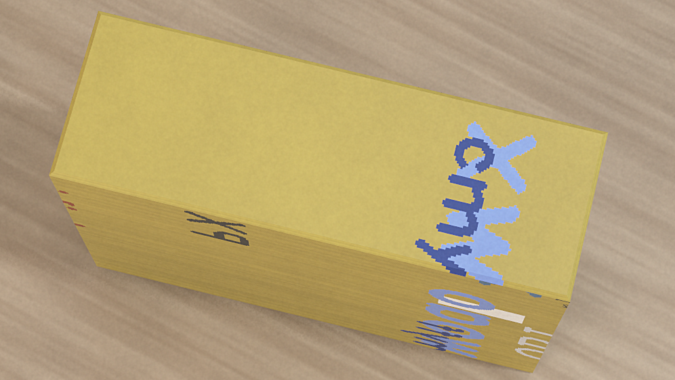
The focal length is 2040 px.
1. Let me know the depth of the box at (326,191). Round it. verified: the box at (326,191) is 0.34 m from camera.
0.34 m
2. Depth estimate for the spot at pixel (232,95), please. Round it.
0.34 m
